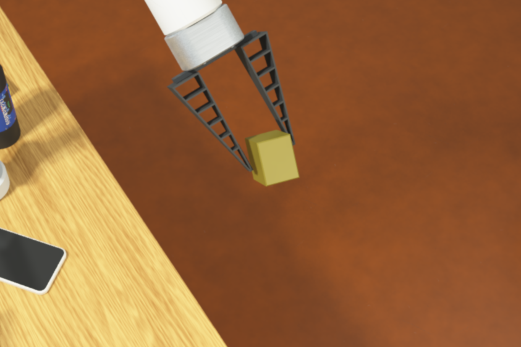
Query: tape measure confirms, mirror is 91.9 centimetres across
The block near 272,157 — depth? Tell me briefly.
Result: 90.7 centimetres or so.
